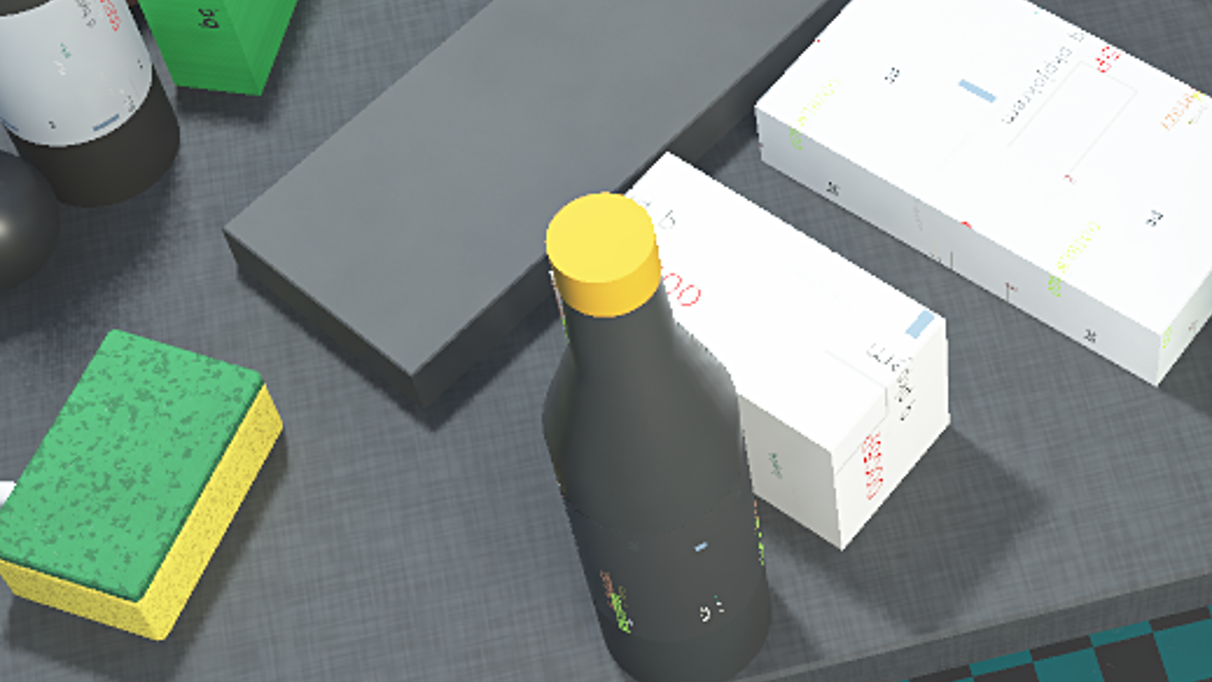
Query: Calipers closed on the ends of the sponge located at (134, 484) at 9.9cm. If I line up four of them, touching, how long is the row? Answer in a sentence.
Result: That would be 39.6cm.
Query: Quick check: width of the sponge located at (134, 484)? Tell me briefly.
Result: 6.9cm wide.
